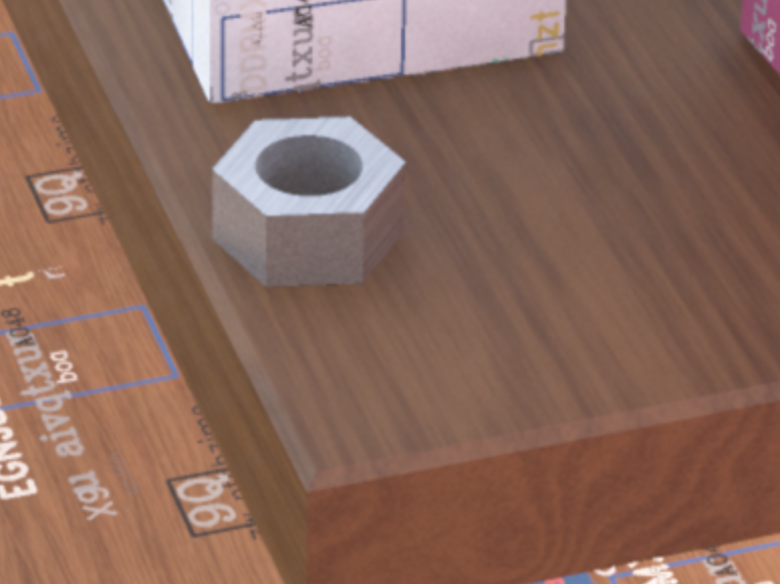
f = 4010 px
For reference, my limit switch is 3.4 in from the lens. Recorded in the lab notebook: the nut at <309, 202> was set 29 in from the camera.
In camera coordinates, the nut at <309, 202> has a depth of 29 in.
